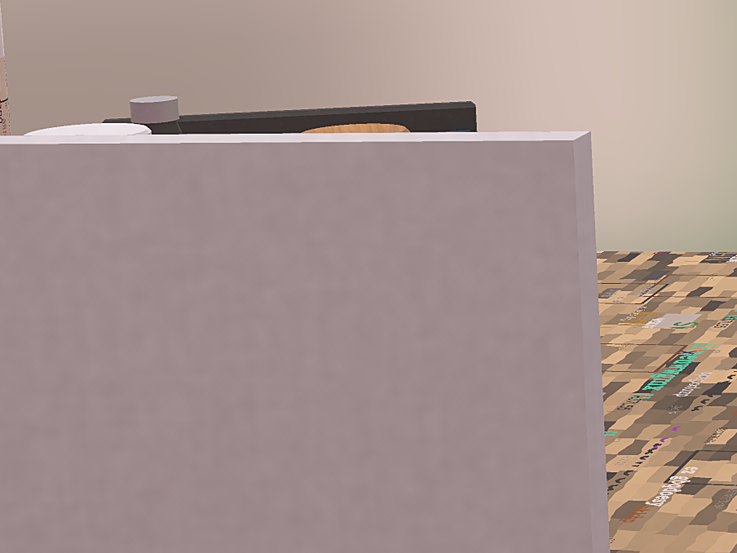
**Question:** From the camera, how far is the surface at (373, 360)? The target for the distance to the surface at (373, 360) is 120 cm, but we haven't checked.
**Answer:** 101 cm.

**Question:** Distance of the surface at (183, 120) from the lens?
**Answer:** 336.1 cm.

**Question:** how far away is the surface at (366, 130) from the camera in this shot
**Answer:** 154.6 cm.

